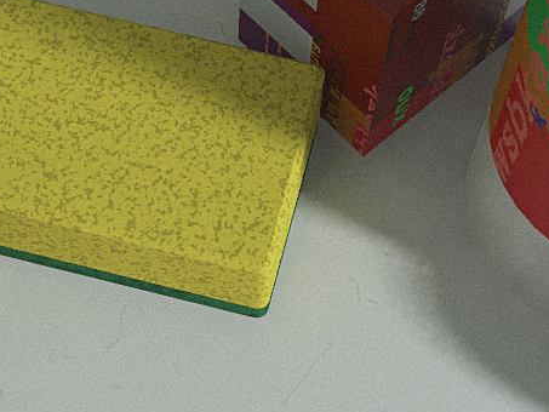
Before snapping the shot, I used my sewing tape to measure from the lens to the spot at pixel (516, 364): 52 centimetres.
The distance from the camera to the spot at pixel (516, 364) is 52 centimetres.
